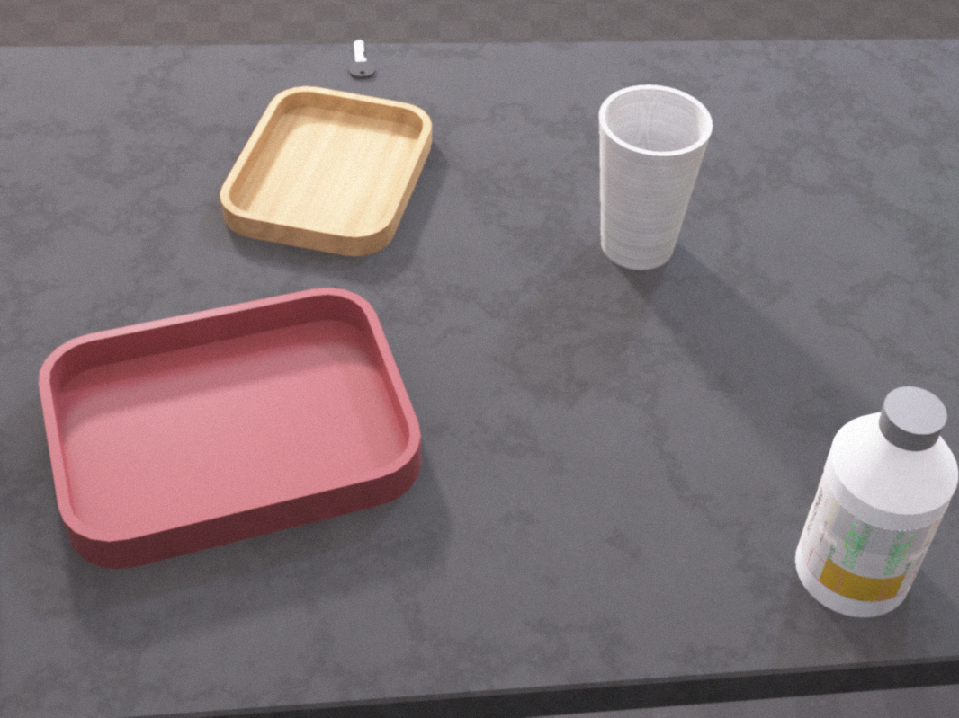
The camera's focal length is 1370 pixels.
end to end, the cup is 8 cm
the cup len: 8 cm
